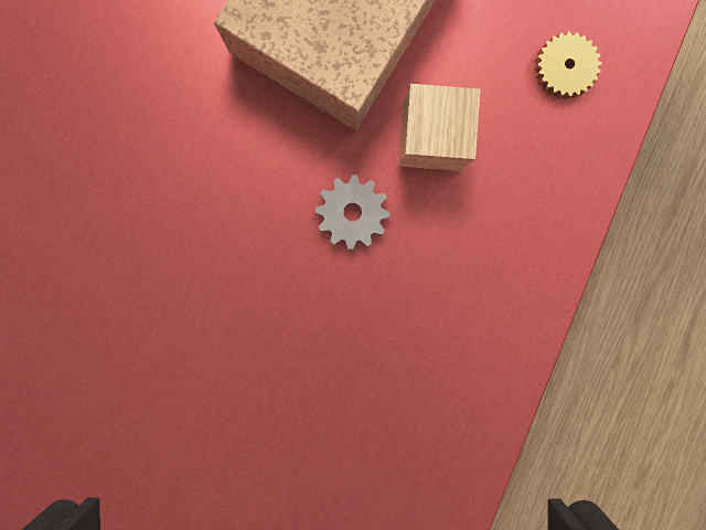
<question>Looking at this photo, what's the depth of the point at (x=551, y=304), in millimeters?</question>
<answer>435 millimetres</answer>
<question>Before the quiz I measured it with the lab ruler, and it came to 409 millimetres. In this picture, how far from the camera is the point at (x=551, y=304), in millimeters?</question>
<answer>409 millimetres</answer>
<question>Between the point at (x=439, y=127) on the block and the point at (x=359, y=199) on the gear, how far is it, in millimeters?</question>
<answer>75 millimetres</answer>
